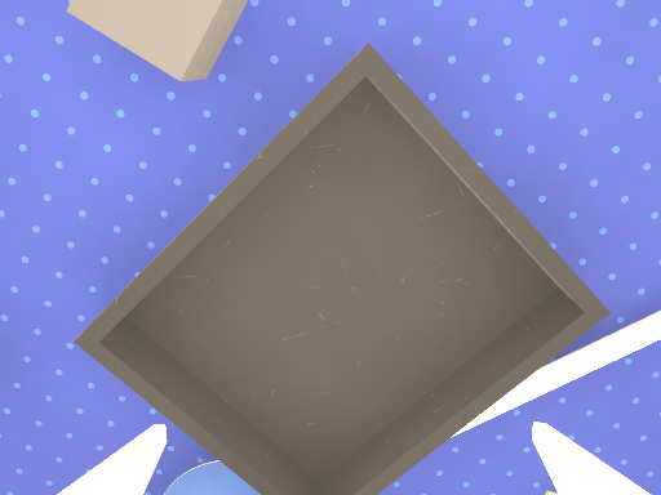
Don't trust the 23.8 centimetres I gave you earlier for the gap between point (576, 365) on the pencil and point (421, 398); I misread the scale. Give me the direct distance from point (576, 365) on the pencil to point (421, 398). 6.4 centimetres
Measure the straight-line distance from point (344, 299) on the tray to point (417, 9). 11.1 centimetres
